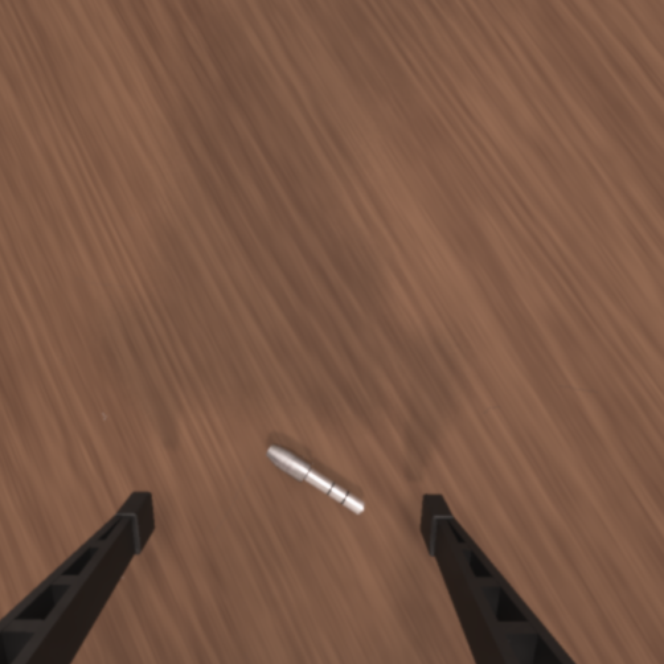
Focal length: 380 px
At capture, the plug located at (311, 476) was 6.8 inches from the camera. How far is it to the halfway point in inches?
3.4
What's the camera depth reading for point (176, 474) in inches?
7.3
